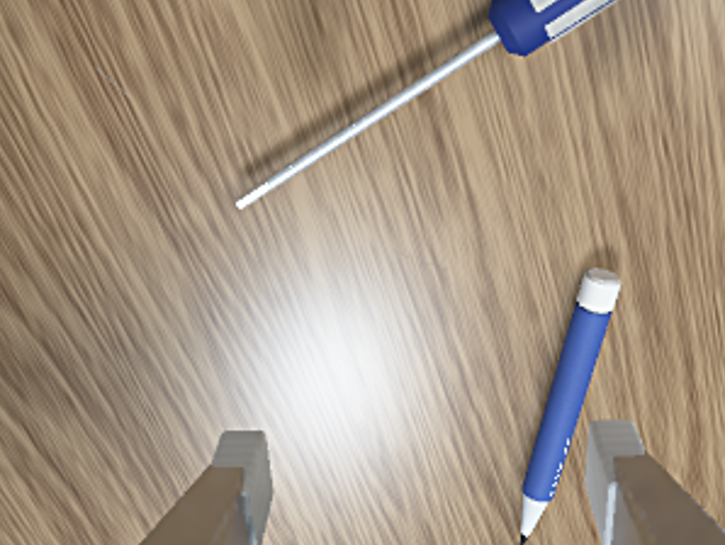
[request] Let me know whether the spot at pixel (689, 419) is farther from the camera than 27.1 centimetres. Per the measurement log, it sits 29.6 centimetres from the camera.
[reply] Yes.
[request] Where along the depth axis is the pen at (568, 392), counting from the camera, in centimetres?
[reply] 27.9 centimetres.
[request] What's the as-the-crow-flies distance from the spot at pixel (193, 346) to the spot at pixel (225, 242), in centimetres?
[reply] 4.1 centimetres.
